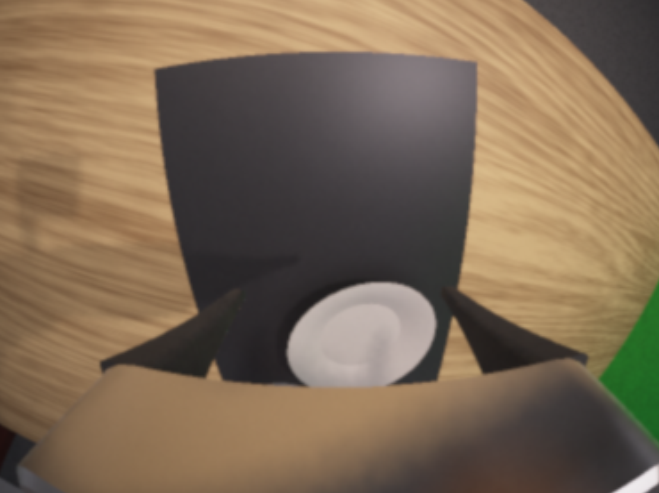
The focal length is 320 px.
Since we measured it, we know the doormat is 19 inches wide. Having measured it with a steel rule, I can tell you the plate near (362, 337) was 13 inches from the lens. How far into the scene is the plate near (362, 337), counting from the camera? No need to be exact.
That's 13 inches.
